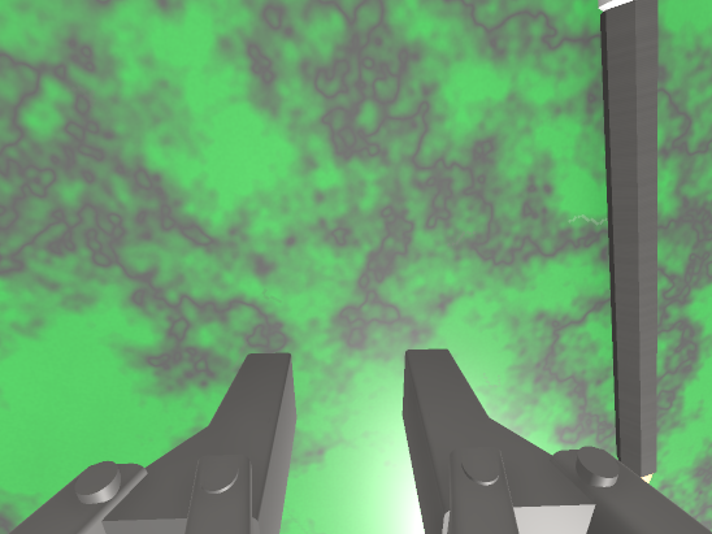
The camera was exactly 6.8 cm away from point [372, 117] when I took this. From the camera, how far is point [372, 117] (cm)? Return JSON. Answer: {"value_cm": 6.8}
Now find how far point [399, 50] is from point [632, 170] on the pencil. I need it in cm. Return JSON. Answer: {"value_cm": 5.1}
